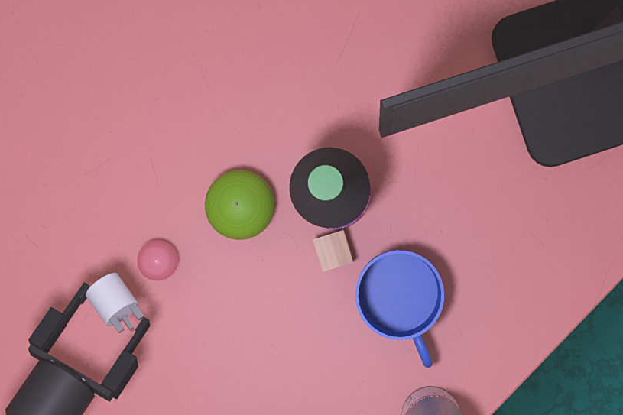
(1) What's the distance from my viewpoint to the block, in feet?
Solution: roughly 4.8 feet
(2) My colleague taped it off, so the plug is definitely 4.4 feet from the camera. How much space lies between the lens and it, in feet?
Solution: 4.4 feet
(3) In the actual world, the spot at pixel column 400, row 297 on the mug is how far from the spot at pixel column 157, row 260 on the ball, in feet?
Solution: roughly 0.8 feet
